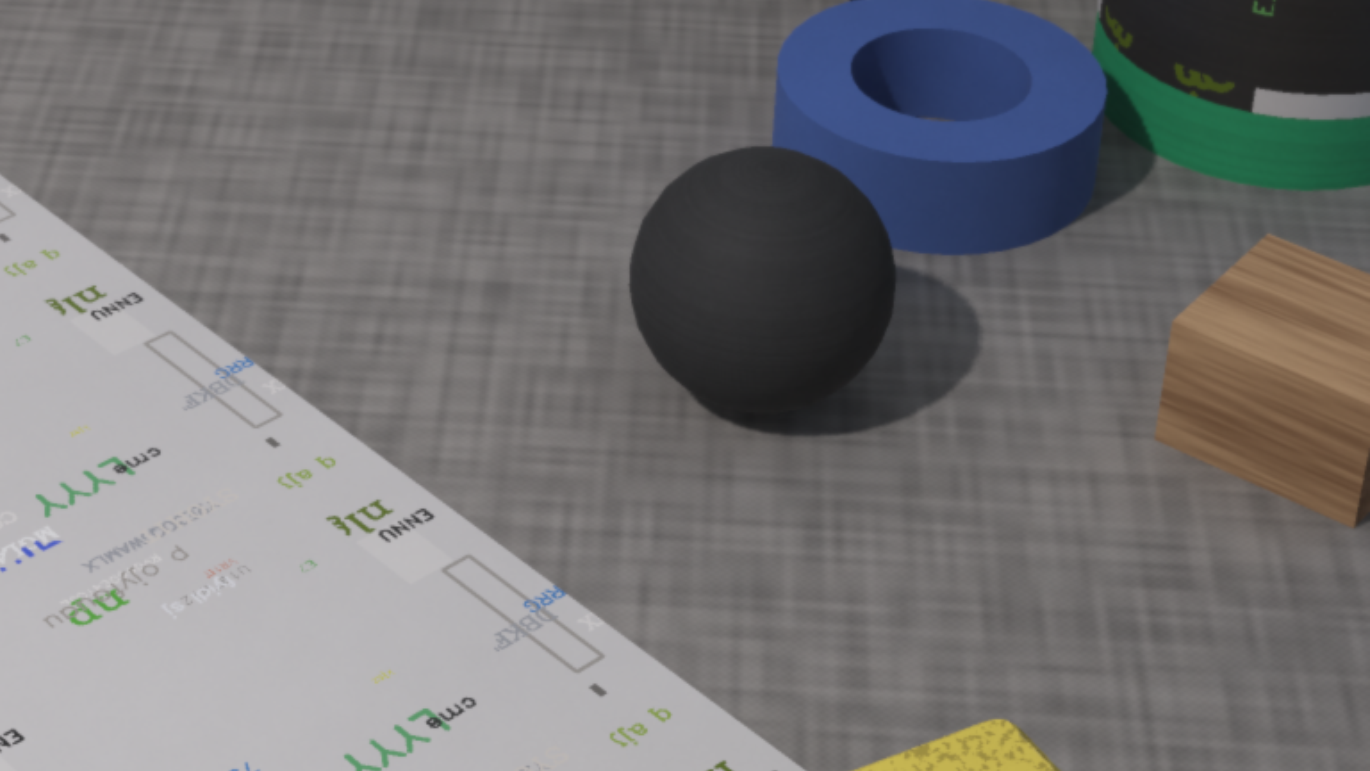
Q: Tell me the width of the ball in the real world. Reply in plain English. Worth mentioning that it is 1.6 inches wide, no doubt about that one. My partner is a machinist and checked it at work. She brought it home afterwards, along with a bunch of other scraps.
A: 1.6 inches wide.
